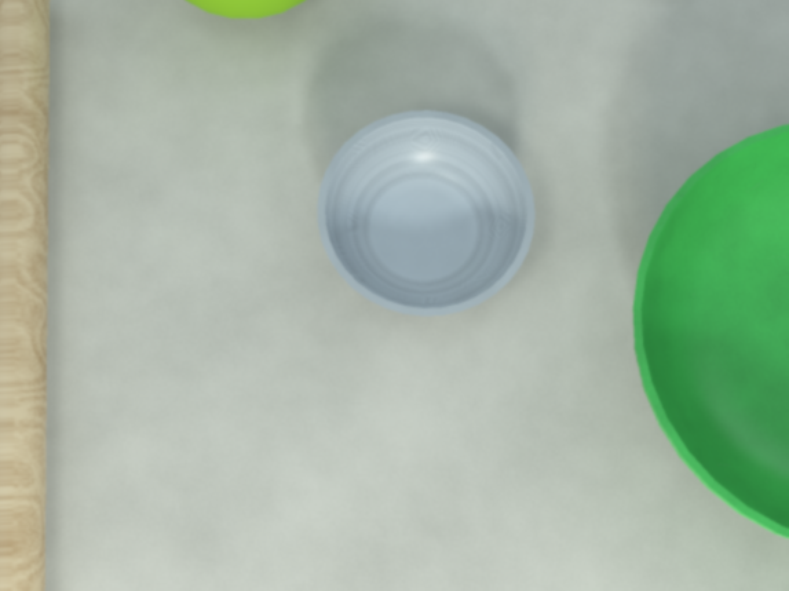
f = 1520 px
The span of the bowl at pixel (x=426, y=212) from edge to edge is 8.2 cm.
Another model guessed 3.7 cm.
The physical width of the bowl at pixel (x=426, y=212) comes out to 8.2 cm.
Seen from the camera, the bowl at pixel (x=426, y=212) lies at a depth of 59.7 cm.
